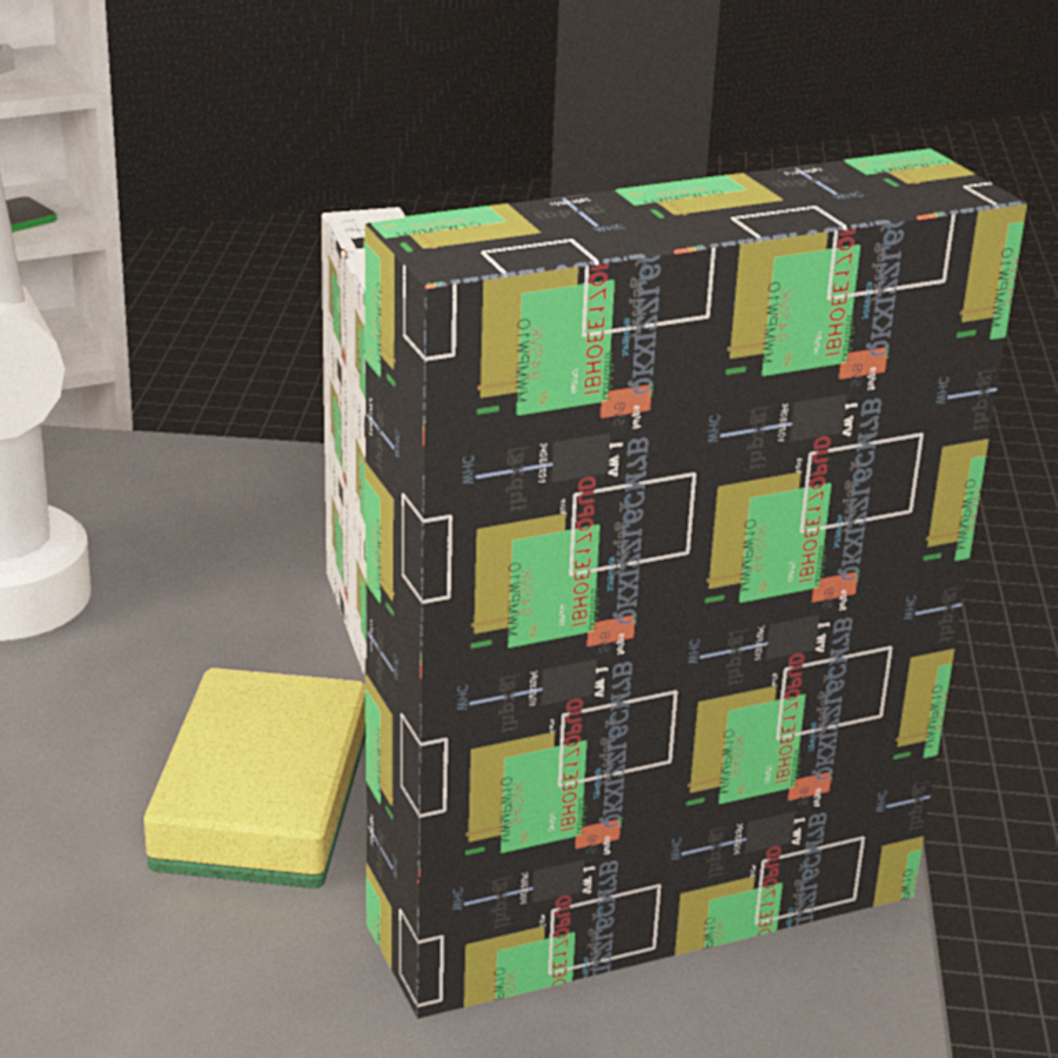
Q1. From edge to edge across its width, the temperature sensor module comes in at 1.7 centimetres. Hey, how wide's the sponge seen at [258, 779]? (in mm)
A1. 72 mm

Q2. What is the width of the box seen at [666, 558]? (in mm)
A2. 202 mm

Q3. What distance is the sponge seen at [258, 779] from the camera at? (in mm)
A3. 782 mm

